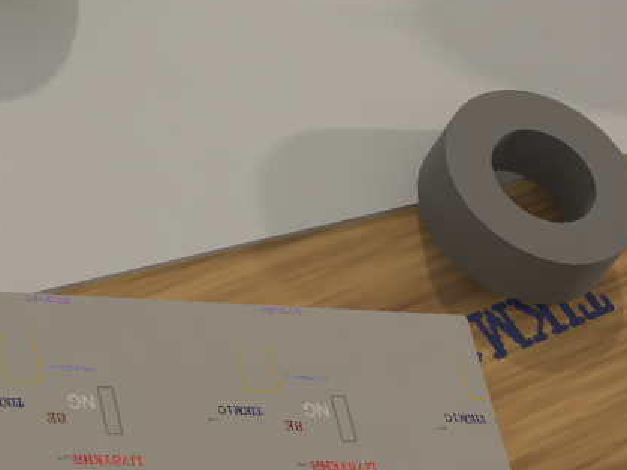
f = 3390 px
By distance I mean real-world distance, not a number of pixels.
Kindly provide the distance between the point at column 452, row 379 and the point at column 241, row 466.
74 millimeters
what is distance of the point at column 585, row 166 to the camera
944 millimeters
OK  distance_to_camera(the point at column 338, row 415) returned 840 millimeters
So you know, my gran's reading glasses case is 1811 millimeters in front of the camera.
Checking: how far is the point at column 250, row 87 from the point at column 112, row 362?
114 millimeters
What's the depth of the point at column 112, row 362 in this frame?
822 millimeters
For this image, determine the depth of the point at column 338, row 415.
840 millimeters
